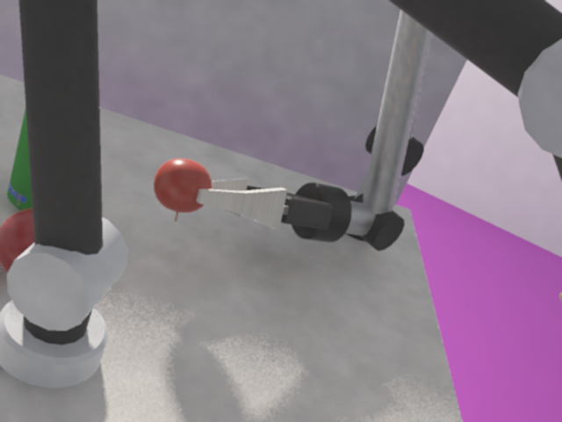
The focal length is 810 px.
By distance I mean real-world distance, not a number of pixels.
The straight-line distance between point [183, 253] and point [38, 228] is 30.1 cm.
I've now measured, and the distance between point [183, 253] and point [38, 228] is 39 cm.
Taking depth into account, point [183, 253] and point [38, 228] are 39 cm apart.
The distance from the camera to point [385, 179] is 126.6 cm.
